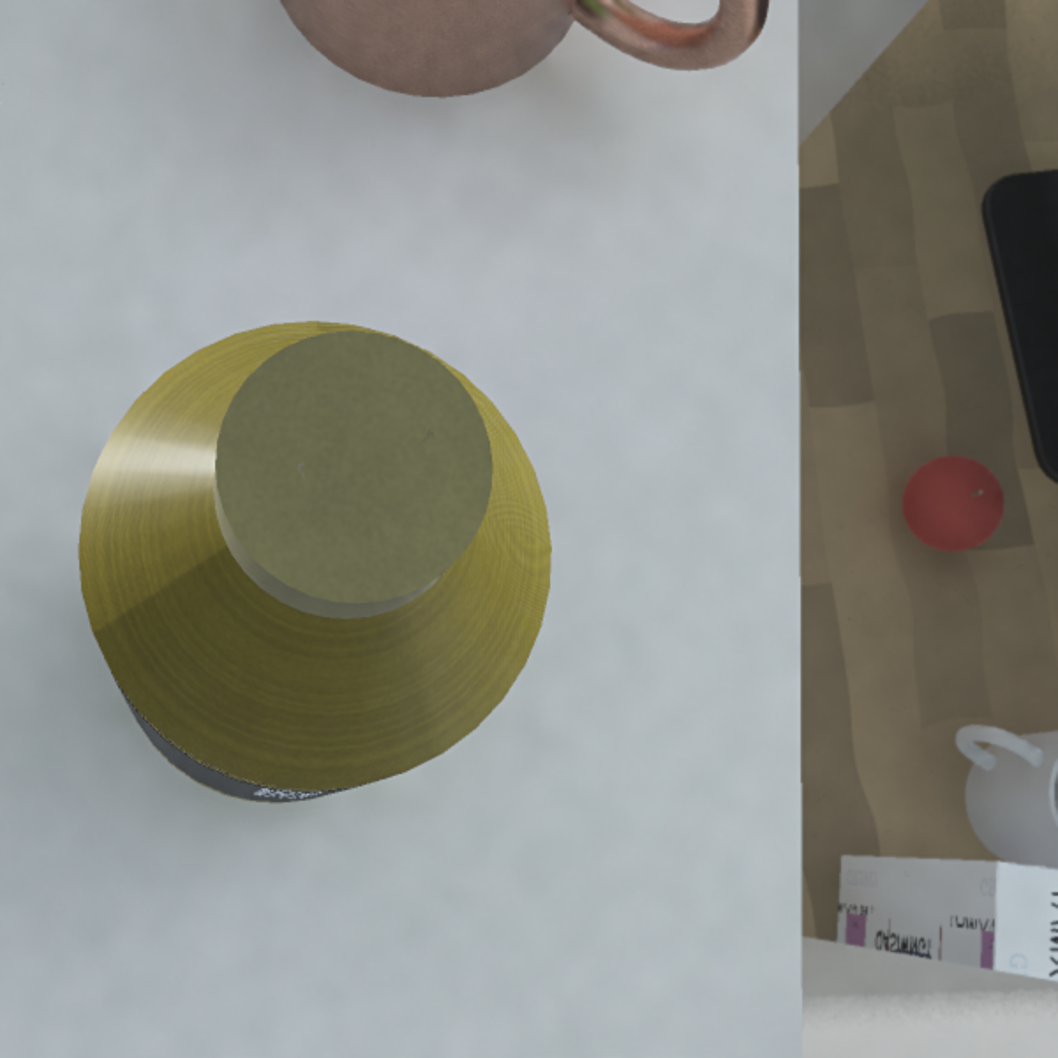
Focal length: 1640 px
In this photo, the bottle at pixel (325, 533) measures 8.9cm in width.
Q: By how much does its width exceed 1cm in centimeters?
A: 7.9
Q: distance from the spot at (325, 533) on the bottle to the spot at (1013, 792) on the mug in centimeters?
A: 127.9
